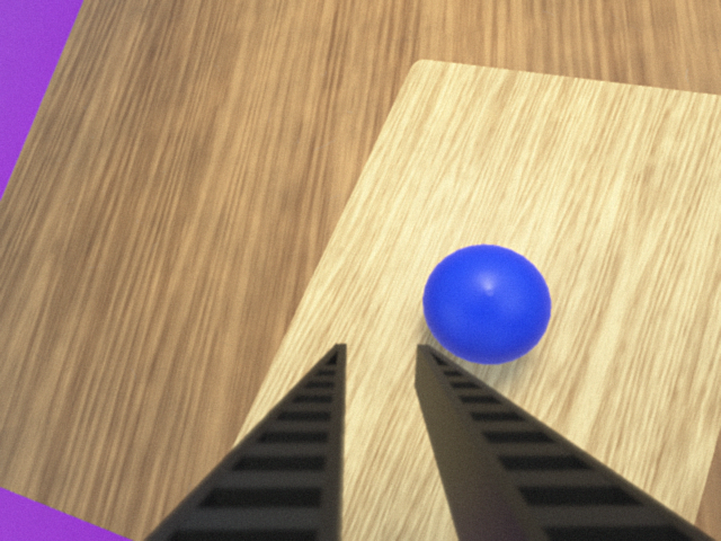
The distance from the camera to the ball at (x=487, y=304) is 5.4 inches.
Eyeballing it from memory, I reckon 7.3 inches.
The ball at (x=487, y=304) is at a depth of 5.4 inches.
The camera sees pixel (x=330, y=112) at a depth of 10.6 inches.
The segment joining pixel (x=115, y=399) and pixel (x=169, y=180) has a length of 7.8 inches.
